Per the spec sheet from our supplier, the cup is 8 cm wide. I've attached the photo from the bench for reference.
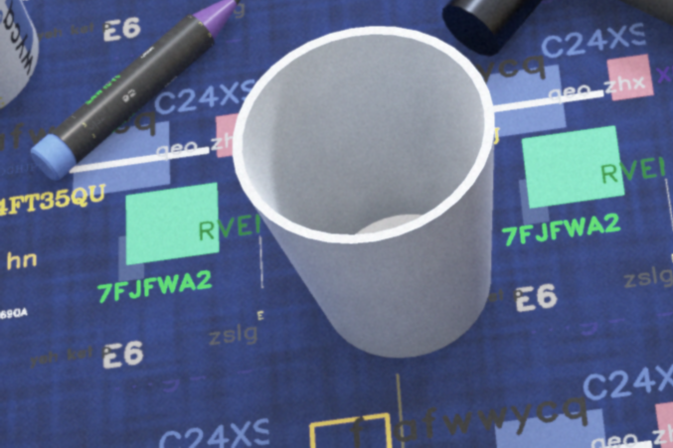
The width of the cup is 8 cm.
